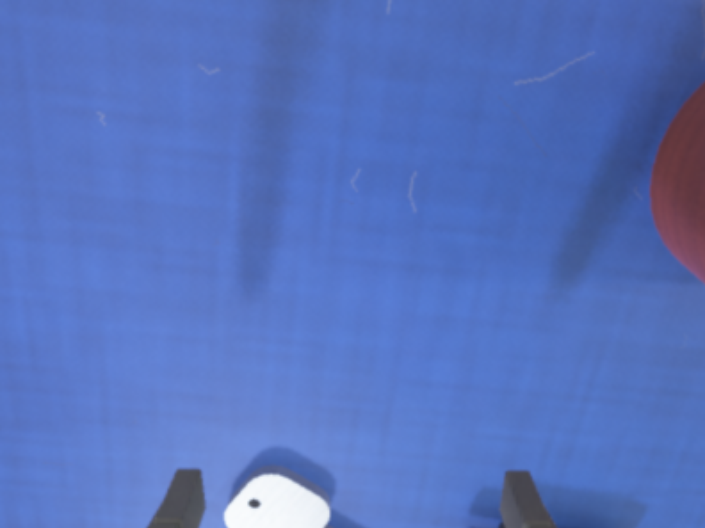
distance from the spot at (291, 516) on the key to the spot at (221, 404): 40 millimetres
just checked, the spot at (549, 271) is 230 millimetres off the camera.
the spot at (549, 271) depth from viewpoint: 230 millimetres
